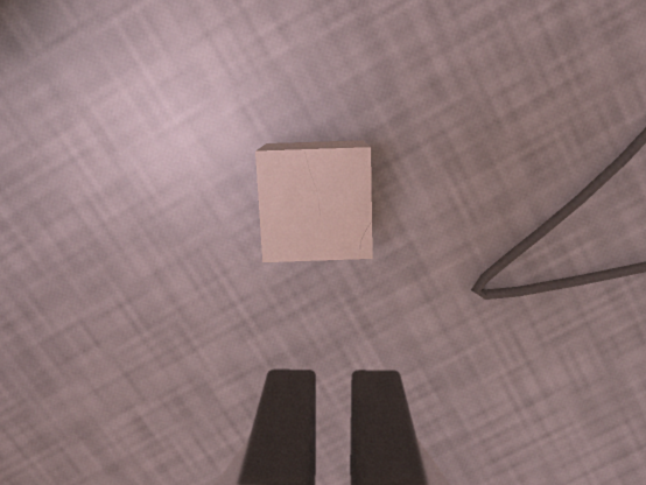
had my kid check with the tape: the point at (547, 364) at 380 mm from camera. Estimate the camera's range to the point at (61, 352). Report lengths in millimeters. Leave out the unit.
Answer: 379
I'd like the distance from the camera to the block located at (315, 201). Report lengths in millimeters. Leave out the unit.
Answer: 298
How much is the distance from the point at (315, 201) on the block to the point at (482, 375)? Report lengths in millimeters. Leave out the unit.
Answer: 176
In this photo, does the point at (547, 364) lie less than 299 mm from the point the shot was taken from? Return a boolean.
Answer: false
